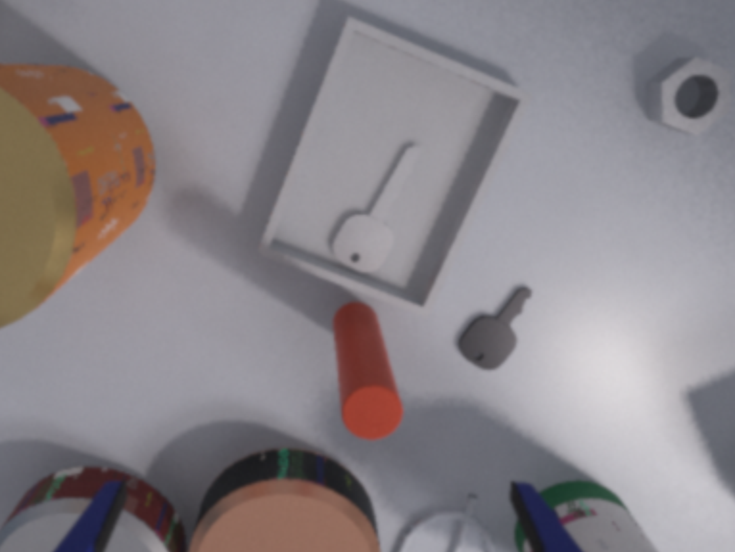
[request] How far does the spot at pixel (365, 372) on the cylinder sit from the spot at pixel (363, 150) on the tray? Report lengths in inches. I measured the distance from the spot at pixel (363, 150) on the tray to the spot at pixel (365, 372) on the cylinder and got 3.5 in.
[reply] 3.5 in, as you mentioned.
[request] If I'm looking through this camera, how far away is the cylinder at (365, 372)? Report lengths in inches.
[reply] 8.4 in from the camera.
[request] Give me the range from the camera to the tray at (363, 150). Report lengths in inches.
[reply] 10.2 in from the camera.
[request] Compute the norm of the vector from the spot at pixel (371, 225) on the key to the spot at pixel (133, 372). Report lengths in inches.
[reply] It comes to 4.5 in.
